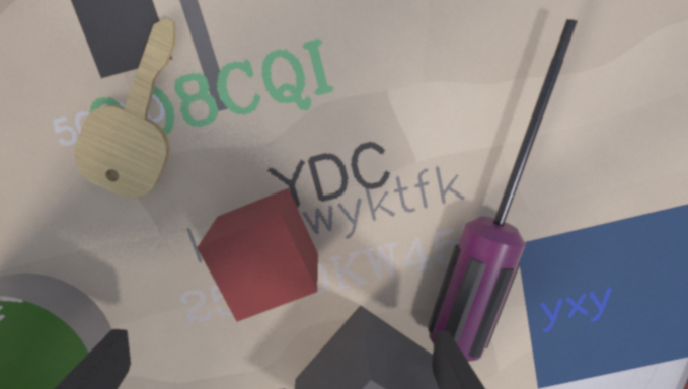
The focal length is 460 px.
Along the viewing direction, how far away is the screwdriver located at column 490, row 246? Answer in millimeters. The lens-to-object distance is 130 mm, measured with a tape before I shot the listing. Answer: 130 mm
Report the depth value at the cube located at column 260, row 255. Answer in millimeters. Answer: approx. 121 mm
